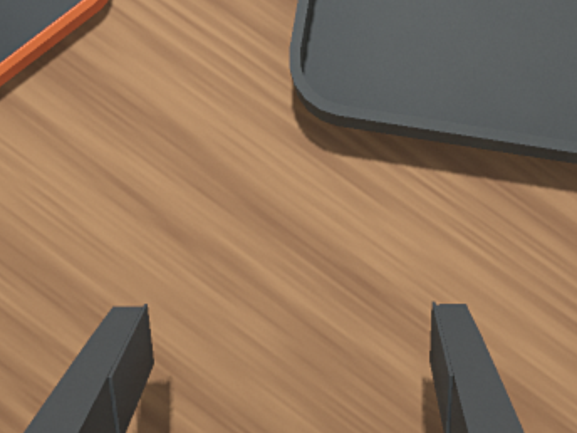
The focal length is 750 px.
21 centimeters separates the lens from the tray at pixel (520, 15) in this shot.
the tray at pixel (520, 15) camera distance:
21 centimeters
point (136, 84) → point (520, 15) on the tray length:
11.2 centimeters
